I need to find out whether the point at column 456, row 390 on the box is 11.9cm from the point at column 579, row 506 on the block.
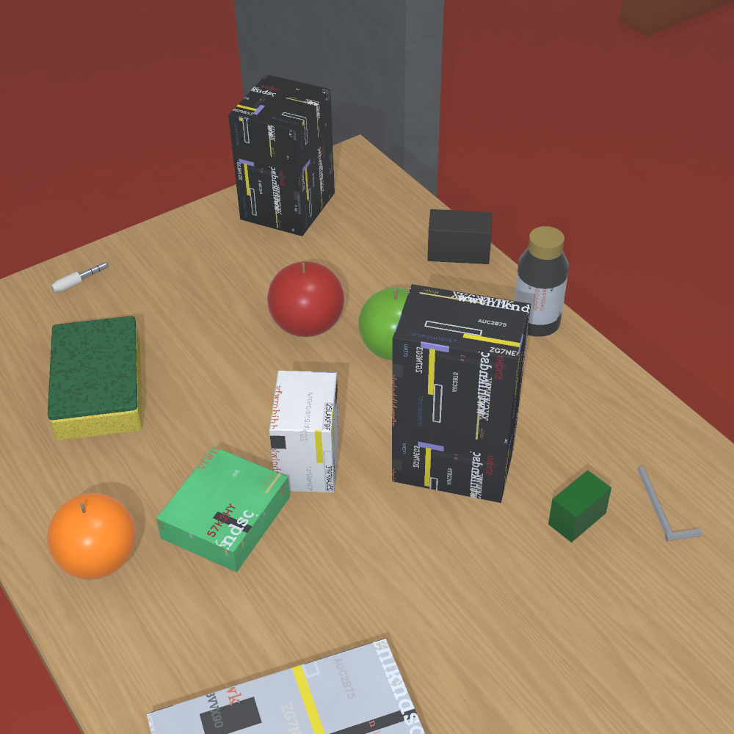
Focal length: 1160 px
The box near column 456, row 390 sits 84.6cm from the camera.
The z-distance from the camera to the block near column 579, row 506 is 87.8cm.
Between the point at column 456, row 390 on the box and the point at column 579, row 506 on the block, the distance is 13.4cm.
